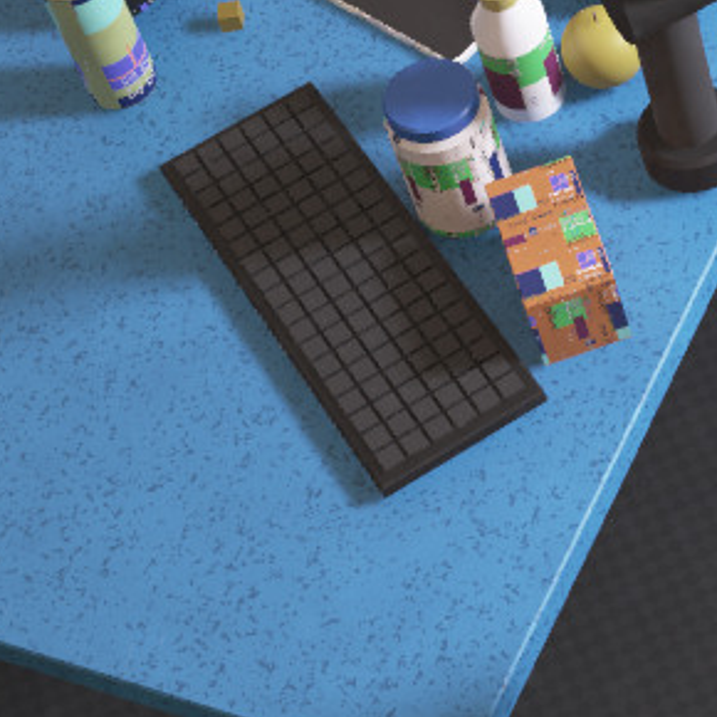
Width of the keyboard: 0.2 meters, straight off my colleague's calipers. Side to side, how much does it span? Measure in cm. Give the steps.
Real size = 20.0 cm (your figure)
So the width is 20.0 cm.
